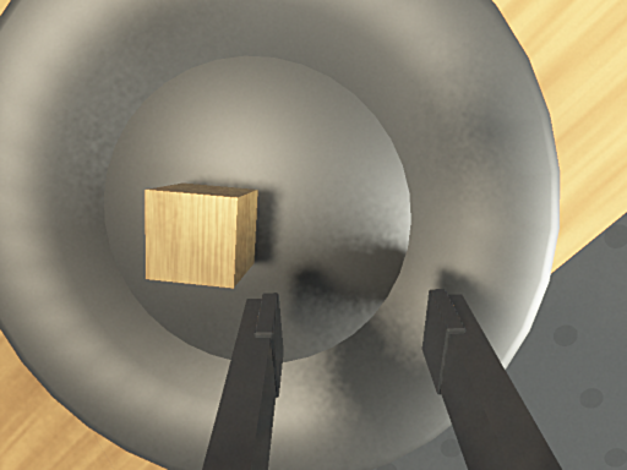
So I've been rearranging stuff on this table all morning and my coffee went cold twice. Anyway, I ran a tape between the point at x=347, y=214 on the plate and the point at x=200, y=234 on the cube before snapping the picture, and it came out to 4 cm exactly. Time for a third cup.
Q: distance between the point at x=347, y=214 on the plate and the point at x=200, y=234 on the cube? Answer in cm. 4 centimetres
